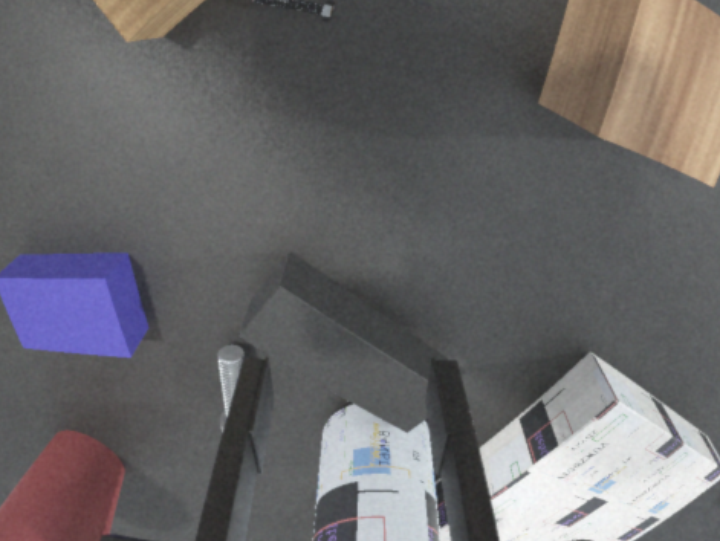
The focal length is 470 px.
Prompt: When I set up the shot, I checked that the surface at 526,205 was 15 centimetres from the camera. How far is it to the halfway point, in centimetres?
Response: 7.5 centimetres

